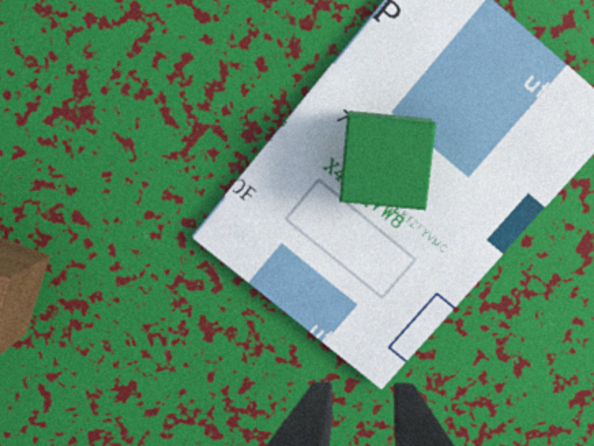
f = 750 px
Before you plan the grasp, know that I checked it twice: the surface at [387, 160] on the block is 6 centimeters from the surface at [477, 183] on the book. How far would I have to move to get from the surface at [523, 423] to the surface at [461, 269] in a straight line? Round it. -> Straight-line distance, the surface at [523, 423] to the surface at [461, 269]: 9 centimeters.
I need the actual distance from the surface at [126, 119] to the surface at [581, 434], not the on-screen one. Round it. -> In the real scene, the surface at [126, 119] and the surface at [581, 434] are separated by 28 centimeters, point to point.
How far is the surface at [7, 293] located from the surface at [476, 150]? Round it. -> A straight line from the surface at [7, 293] to the surface at [476, 150] would be 22 centimeters long.
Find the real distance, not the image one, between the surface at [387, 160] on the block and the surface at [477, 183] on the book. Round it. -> The 3D distance between the surface at [387, 160] on the block and the surface at [477, 183] on the book comes to 6 centimeters.
